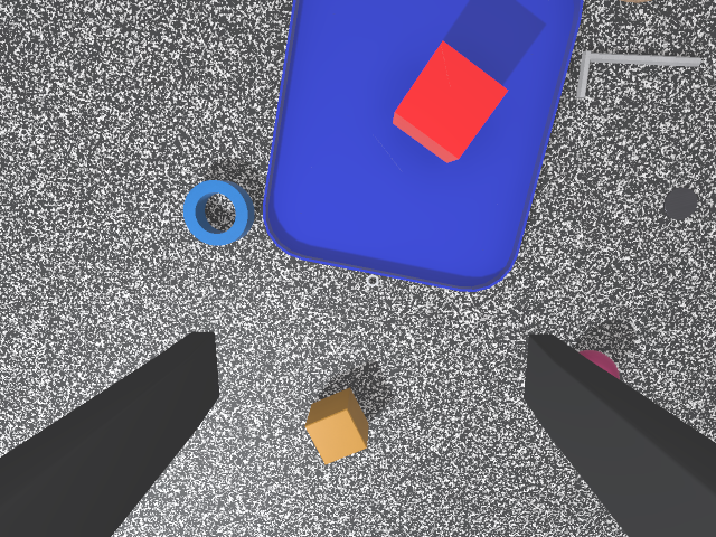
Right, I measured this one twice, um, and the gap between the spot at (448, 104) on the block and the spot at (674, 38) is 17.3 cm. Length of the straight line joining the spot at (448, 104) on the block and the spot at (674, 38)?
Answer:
No need to estimate: it's 17.3 cm.
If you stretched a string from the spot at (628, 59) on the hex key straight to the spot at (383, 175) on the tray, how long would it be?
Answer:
Straight line: 18 cm.
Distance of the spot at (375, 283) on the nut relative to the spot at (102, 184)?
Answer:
Straight line: 21.7 cm.
